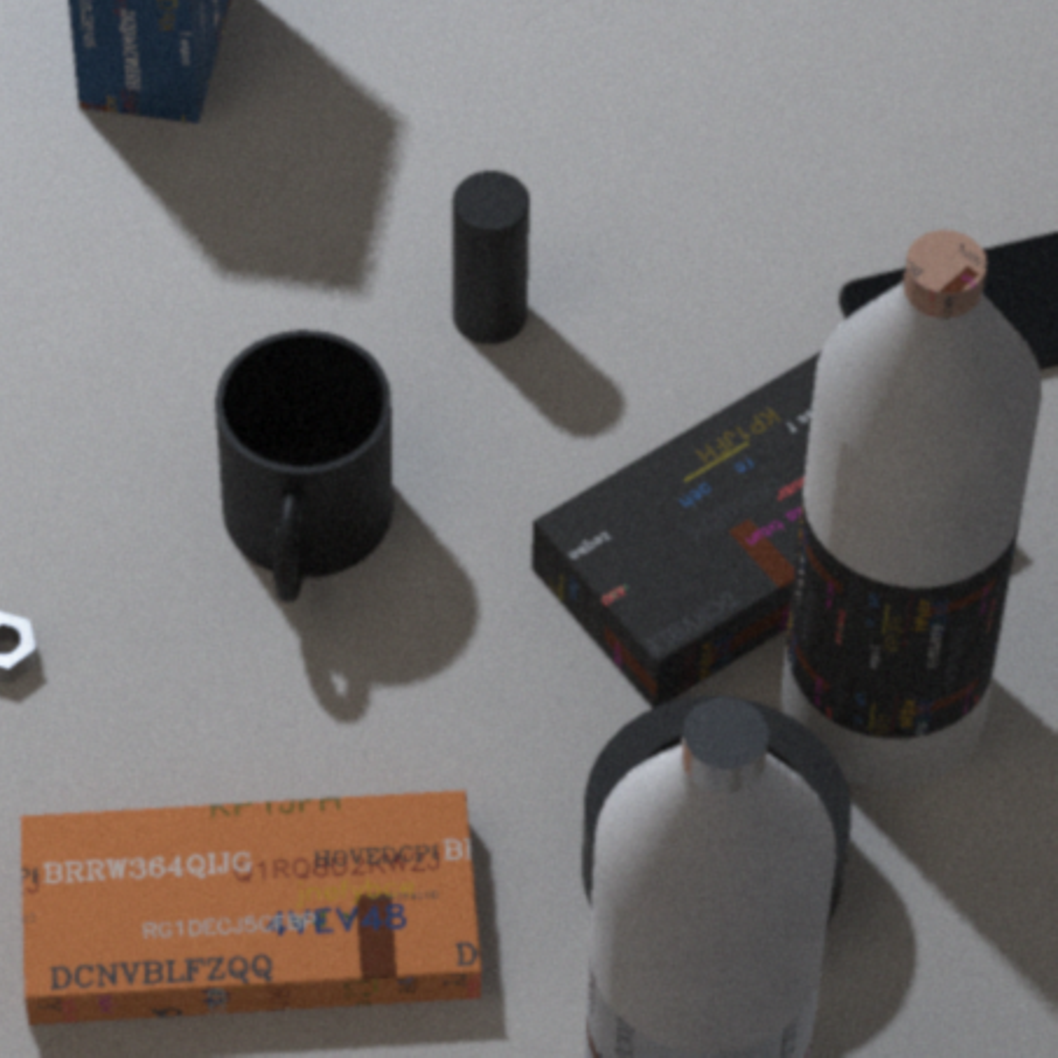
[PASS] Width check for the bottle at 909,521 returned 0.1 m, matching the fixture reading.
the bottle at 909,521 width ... 0.1 m
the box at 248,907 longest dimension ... 0.22 m
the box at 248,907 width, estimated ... 0.1 m
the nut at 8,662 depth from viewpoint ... 2.39 m
